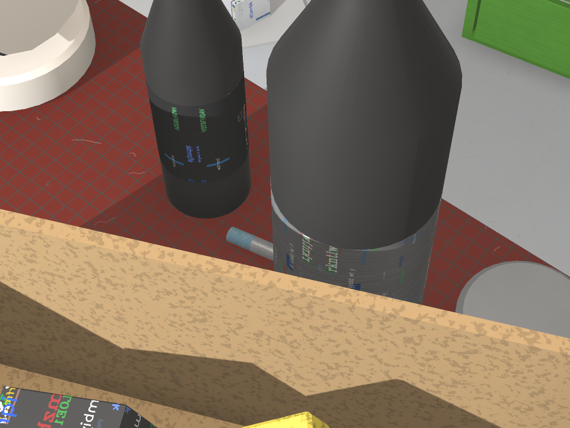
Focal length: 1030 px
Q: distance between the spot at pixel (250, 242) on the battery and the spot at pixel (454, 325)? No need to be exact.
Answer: 24 cm
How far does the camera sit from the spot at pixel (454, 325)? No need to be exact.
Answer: 46 cm
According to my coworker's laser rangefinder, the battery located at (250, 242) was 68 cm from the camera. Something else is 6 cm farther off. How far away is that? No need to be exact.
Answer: 74 cm
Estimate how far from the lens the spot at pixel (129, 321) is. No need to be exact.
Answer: 54 cm
